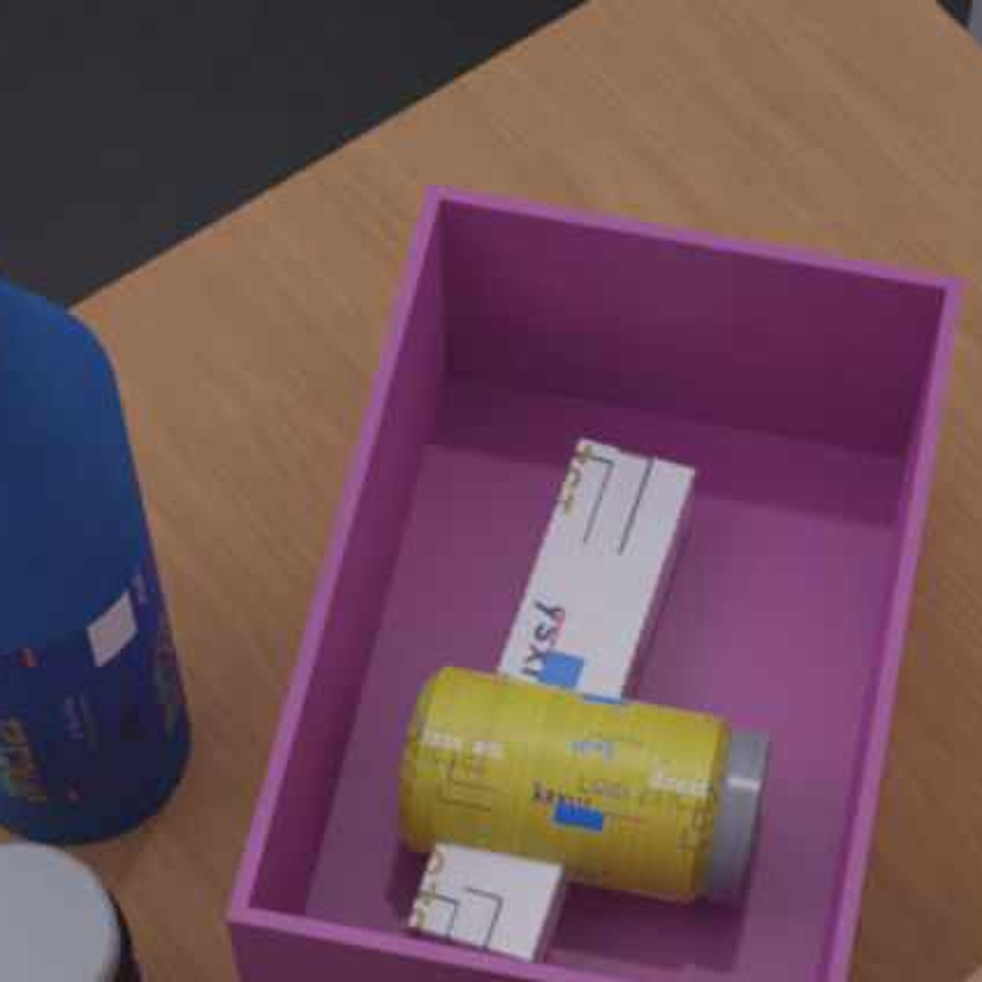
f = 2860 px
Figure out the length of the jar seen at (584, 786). 12.6 centimeters
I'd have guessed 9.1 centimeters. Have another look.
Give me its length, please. 12.6 centimeters
